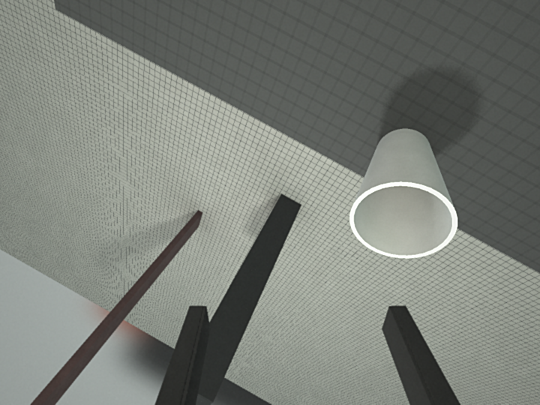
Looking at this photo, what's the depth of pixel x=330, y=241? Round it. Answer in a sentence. The camera sees pixel x=330, y=241 at a depth of 67 inches.
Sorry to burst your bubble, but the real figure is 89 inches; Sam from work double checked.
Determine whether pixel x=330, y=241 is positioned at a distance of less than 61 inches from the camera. No.
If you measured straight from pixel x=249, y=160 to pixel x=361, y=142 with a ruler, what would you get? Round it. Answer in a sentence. Going straight from pixel x=249, y=160 to pixel x=361, y=142 covers 67 inches.
